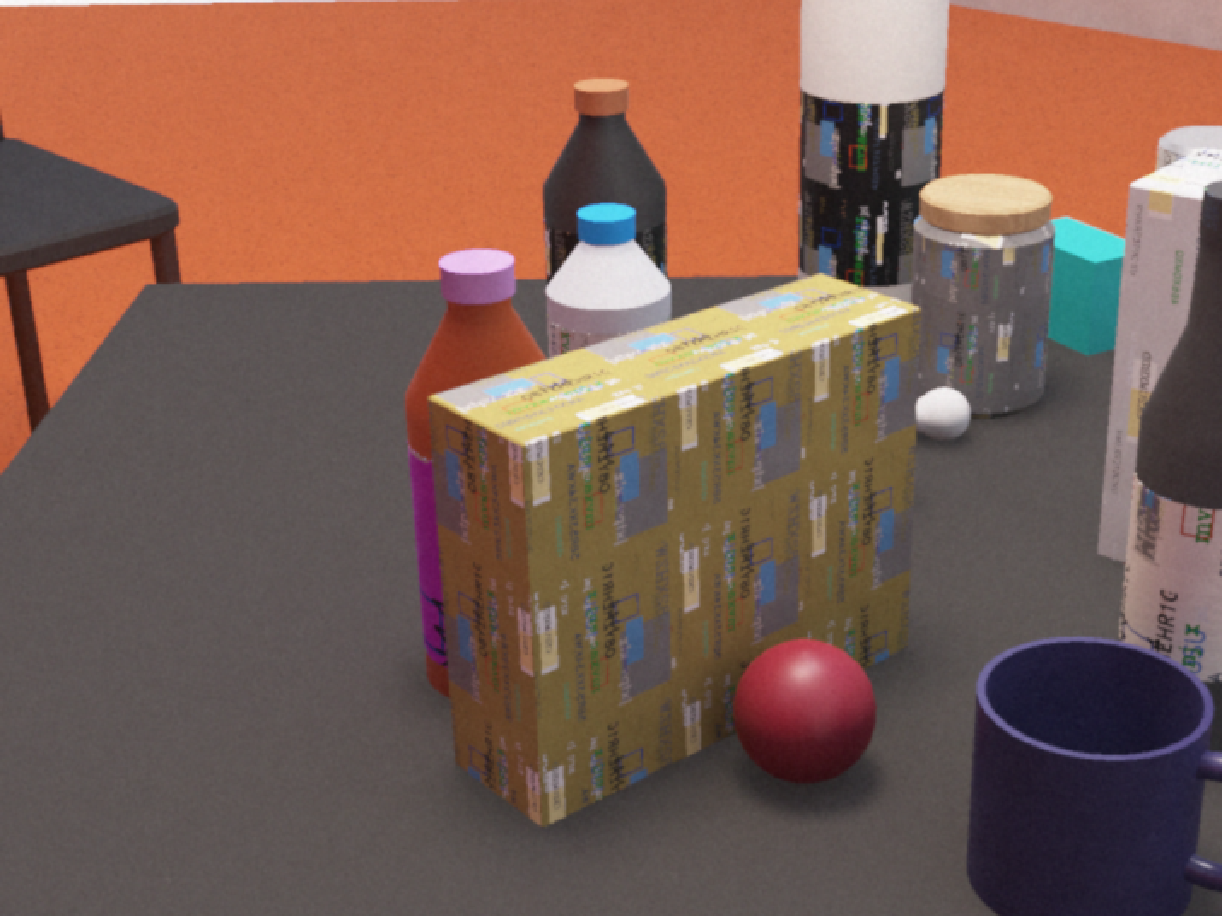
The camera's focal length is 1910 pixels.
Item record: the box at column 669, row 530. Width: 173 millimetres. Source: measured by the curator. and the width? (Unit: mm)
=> 173 millimetres
